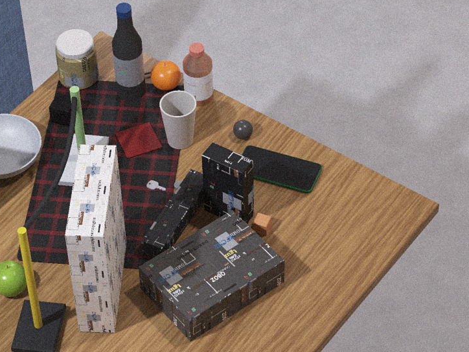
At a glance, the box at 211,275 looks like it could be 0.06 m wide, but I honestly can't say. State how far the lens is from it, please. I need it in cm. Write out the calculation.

True size ≈ 23.0 cm
Endpoints: (159, 307), (264, 240)
Size in pixels = √((264 − 159)² + (307 − 240)²) = 125 px
Focal length ≈ 1710 px
Depth = focal length × true size / size in pixels = 1710 × 23.0 / 125 = 314.6 cm
